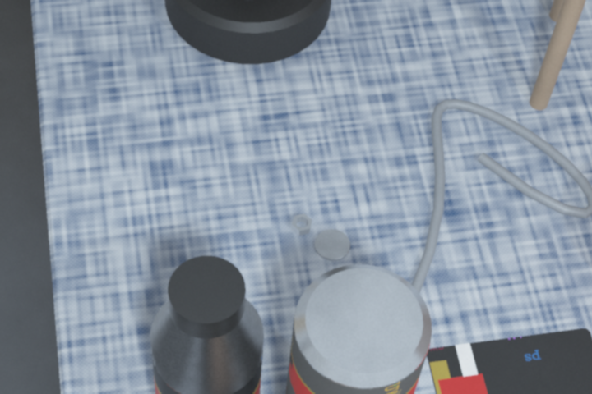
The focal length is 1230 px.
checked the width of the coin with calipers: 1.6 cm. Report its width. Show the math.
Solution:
Real span = 1.6 cm, as given
No estimate is needed, so the answer is 1.6 cm.
